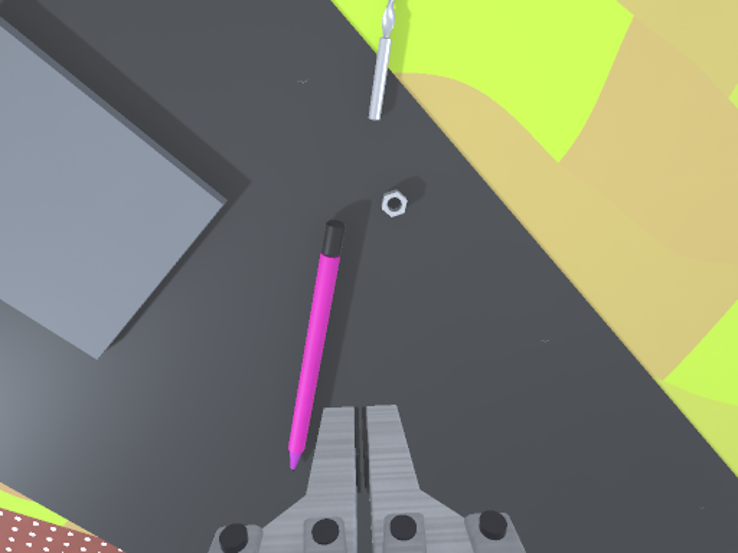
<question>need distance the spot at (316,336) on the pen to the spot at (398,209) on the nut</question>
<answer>3 inches</answer>
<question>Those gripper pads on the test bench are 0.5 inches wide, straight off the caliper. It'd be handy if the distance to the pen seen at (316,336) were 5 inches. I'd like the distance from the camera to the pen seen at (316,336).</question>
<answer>8 inches</answer>
